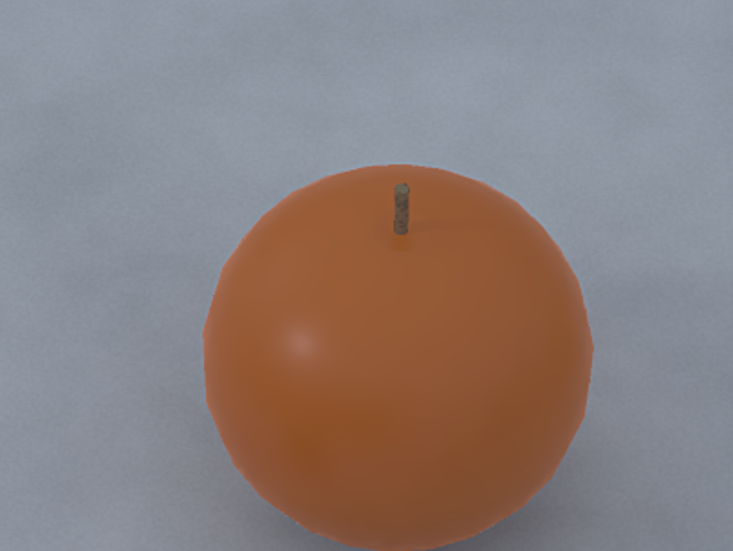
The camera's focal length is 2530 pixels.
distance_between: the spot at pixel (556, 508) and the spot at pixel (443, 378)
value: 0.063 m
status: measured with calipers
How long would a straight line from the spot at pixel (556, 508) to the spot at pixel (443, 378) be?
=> The spot at pixel (556, 508) and the spot at pixel (443, 378) are 0.063 m apart.
